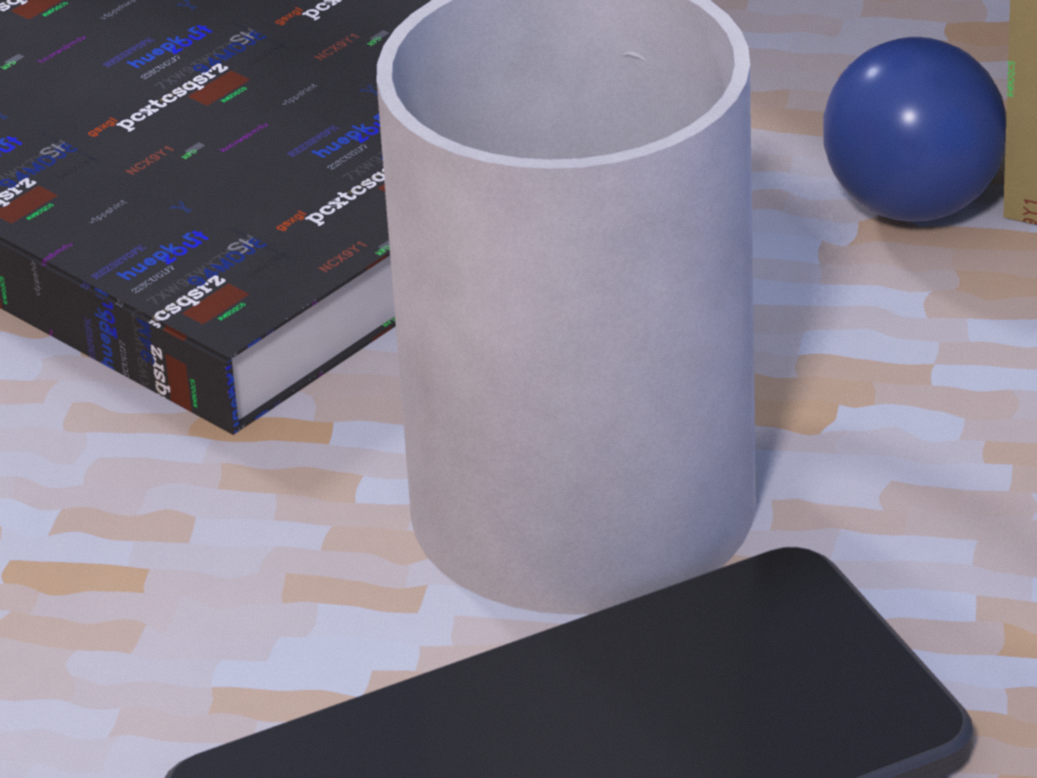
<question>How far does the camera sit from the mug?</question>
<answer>81.3 cm.</answer>
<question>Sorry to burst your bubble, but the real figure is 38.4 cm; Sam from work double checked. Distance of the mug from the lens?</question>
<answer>38.4 cm.</answer>
